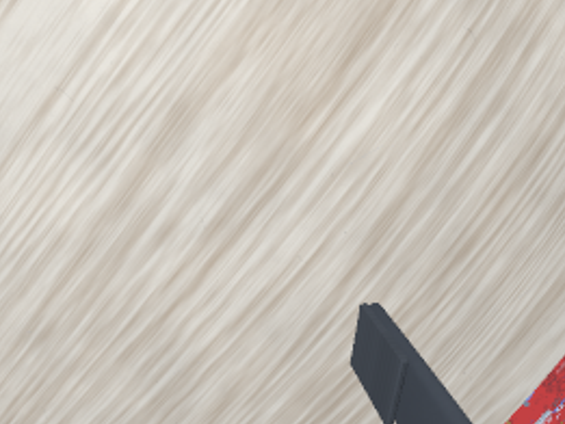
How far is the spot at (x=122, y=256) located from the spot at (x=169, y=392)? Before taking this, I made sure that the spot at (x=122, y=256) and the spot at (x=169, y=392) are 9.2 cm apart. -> 9.2 cm.
